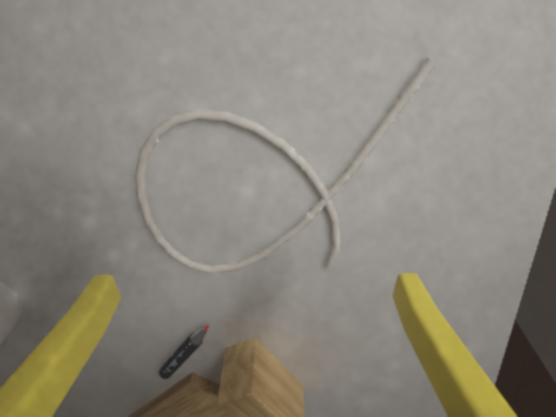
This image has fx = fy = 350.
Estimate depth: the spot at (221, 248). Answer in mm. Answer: Approx. 263 mm.
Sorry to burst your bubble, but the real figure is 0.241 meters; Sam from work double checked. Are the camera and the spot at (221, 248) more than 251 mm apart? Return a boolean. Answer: False
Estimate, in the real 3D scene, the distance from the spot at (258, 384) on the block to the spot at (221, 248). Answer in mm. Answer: Approx. 114 mm.
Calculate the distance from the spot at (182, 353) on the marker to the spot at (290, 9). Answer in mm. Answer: Approx. 261 mm.
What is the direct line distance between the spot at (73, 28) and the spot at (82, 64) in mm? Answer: Approx. 16 mm.
